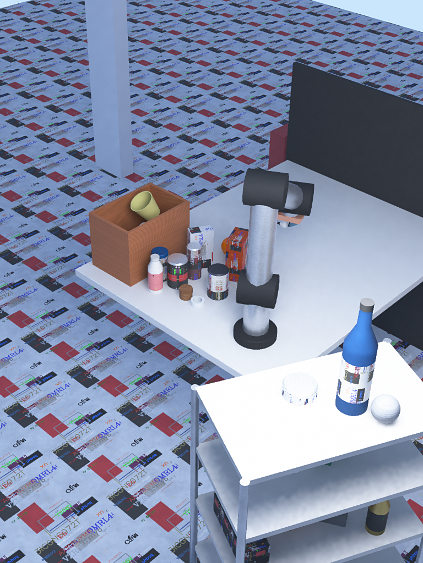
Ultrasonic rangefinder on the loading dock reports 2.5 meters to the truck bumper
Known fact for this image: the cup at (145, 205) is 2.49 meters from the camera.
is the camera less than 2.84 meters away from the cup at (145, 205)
yes
